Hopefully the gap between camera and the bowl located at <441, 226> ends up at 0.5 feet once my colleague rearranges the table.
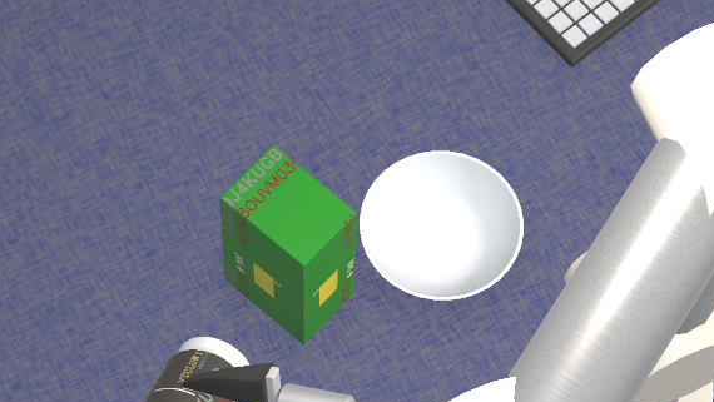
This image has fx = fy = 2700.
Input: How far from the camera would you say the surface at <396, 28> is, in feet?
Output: 8
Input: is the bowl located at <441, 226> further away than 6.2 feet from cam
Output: Yes
